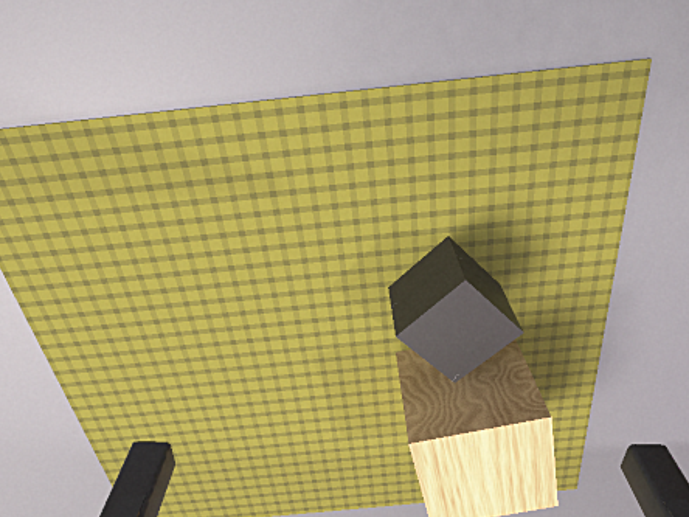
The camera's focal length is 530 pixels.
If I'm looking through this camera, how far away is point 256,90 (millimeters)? Point 256,90 sits about 208 millimeters away.
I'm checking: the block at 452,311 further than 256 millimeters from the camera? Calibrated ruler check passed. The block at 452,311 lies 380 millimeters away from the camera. yes
